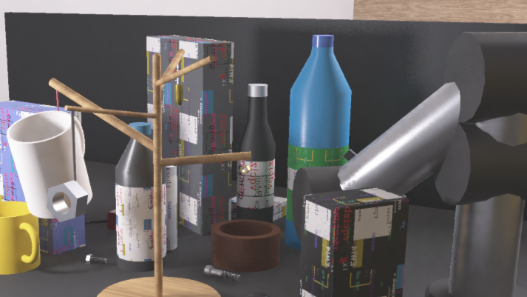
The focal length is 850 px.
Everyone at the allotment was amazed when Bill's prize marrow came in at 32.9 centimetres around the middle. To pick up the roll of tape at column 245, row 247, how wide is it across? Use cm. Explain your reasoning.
Depth: about 118.9 cm
Edges: (211, 244), (279, 246)
Apparent size = sqrt((279 - 211)^2 + (246 - 244)^2) = 68 px
Physical size = depth * apparent size / focal length = 118.9 * 68 / 850 = 9.5 cm
